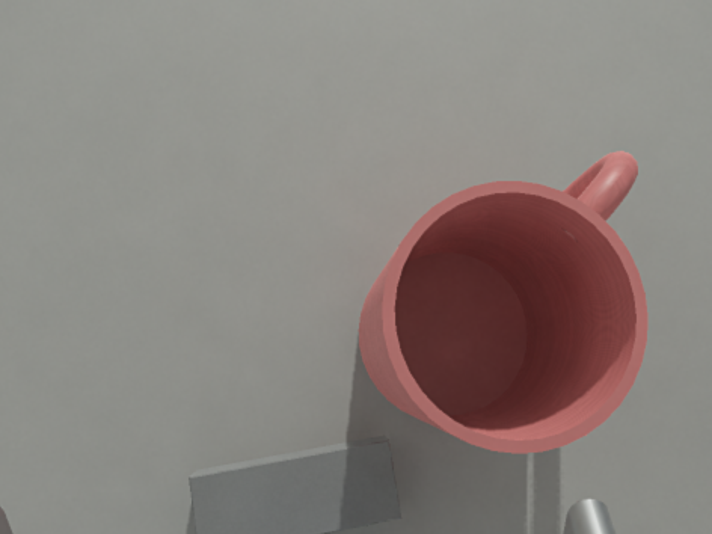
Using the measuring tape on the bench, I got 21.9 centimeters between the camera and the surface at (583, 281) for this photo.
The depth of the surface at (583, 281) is 21.9 centimeters.
